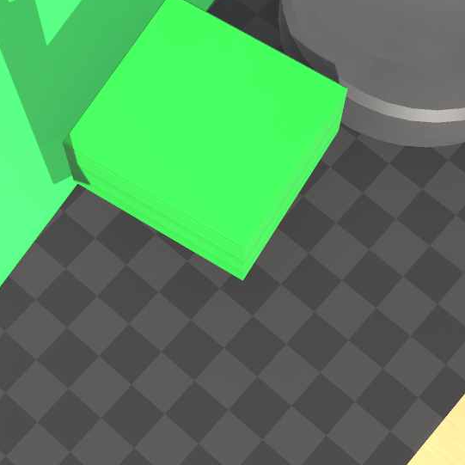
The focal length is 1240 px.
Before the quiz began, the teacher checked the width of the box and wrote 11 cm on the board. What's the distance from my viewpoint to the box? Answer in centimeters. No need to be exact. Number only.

59

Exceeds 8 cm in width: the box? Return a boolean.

True

